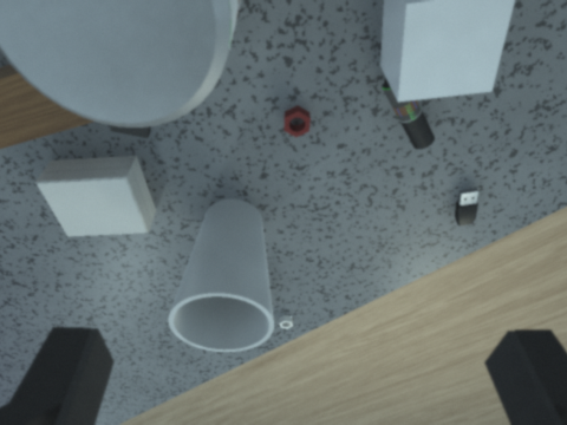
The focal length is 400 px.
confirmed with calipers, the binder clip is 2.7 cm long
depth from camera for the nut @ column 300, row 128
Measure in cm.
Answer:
25.8 cm
